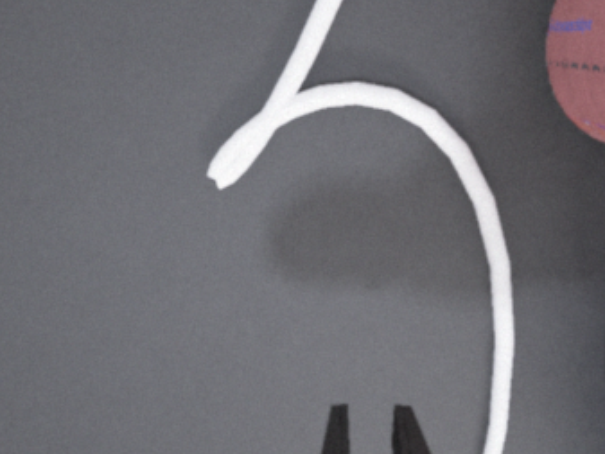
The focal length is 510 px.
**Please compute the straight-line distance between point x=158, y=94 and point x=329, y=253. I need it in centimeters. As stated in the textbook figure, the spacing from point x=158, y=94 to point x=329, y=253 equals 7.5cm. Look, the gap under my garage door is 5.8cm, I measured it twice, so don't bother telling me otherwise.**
7.5

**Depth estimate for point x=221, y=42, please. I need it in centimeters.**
15.3

